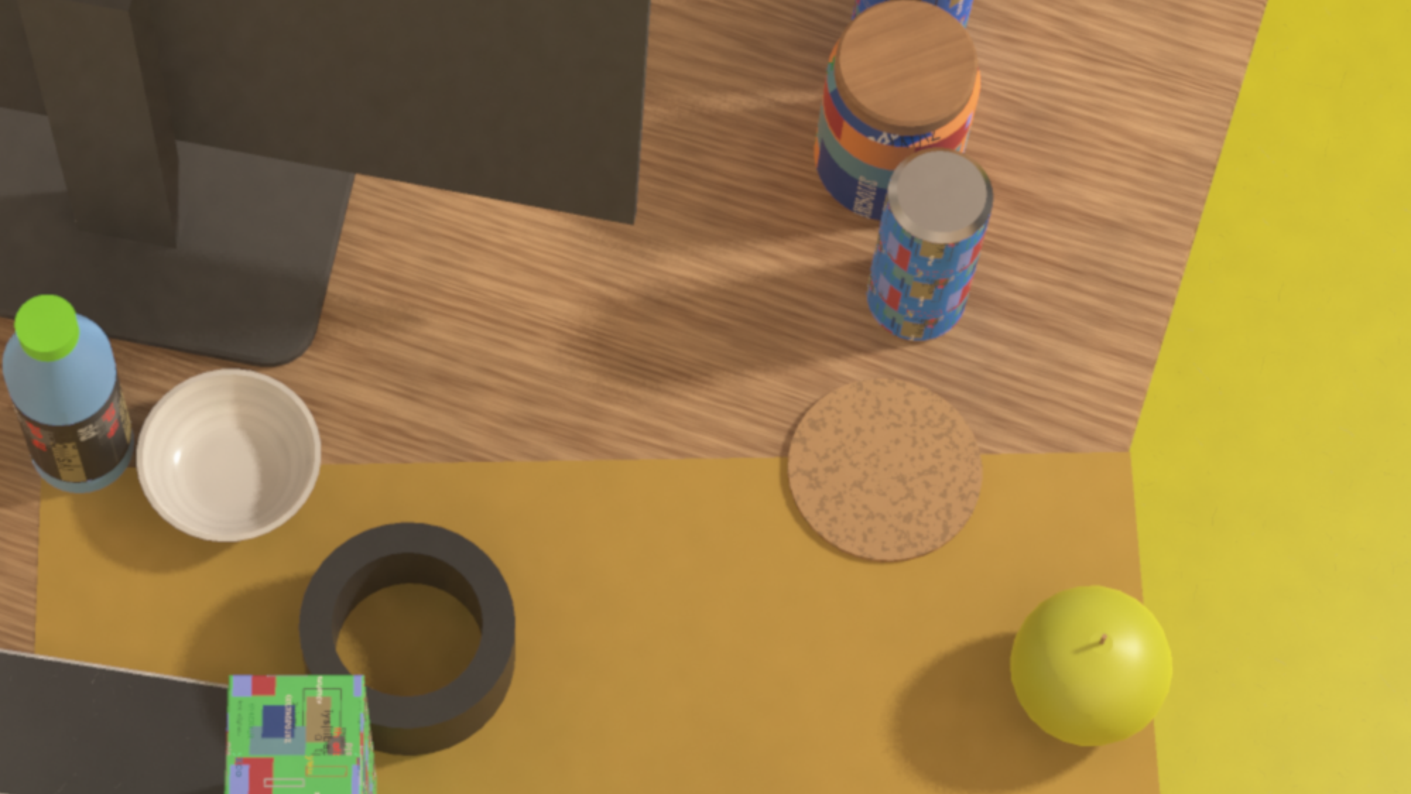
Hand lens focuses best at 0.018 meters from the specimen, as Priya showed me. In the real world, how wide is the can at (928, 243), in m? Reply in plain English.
Maybe 0.05 meters.

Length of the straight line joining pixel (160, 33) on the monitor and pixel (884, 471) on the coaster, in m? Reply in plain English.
About 0.45 meters, straight-line.

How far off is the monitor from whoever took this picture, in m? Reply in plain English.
1.82 meters.

